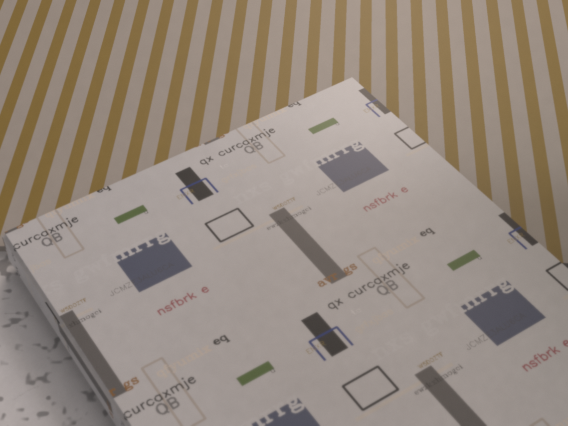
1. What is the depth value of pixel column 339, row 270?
288 millimetres
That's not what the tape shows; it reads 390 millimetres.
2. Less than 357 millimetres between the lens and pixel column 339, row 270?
no
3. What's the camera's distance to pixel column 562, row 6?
521 millimetres
